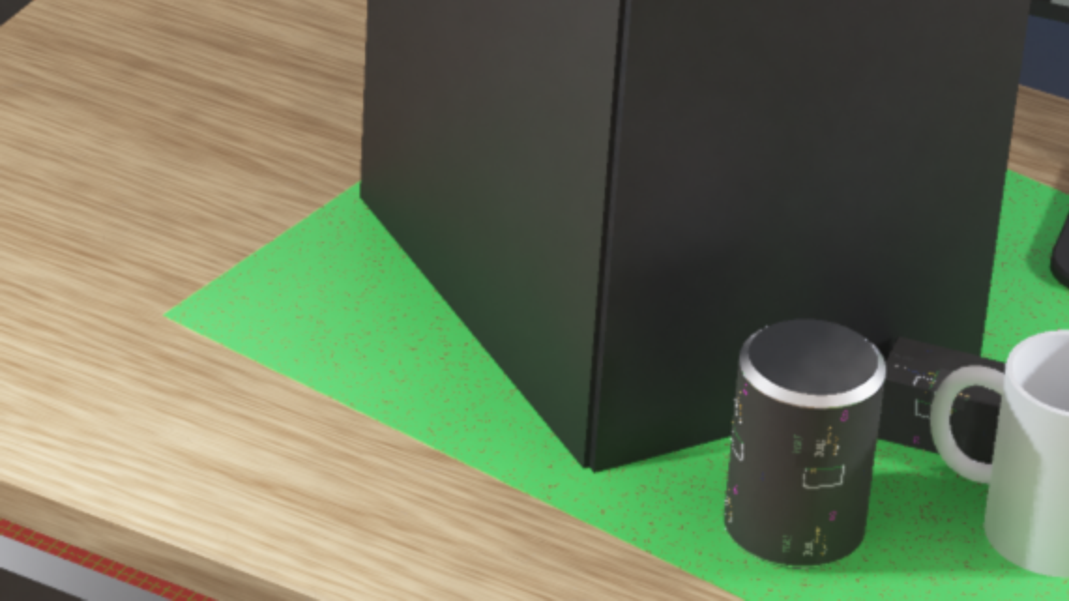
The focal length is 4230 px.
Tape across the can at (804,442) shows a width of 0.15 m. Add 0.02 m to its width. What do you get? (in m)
0.17 m
